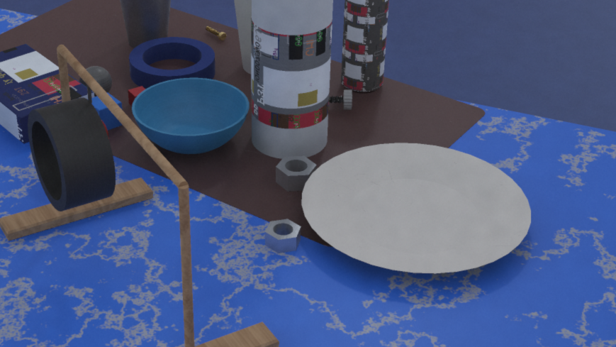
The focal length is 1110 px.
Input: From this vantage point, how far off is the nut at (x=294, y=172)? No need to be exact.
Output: Approx. 119 centimetres.
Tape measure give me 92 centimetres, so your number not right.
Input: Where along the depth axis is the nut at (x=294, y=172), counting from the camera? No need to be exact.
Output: 92 centimetres.
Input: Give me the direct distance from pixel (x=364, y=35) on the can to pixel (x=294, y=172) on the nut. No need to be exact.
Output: Approx. 18 centimetres.
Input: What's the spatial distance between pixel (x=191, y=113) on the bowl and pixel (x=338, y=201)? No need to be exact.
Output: Approx. 19 centimetres.
